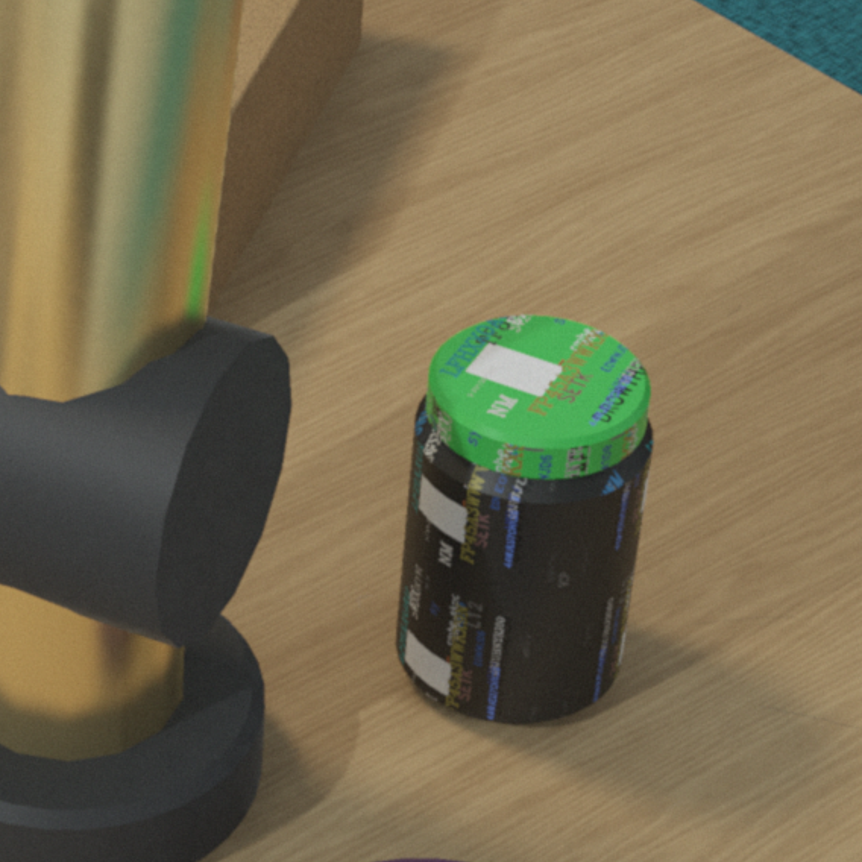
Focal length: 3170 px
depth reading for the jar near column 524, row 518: 93 cm
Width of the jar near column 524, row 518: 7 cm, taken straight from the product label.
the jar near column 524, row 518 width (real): 7 cm
